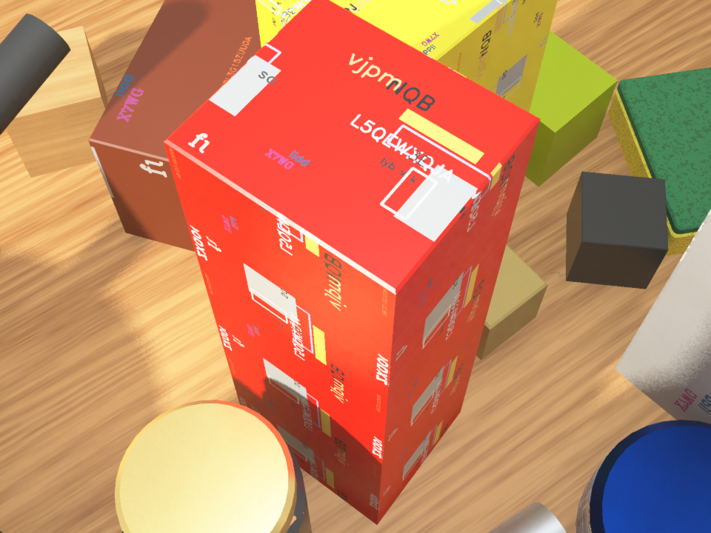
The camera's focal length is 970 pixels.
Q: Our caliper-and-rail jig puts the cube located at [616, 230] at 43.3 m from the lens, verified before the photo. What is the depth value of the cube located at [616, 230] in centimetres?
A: That 43.3 m doesn't fit this picture. I'd estimate 43.3 cm.
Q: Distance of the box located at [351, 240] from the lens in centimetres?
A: Approximately 22.7 cm
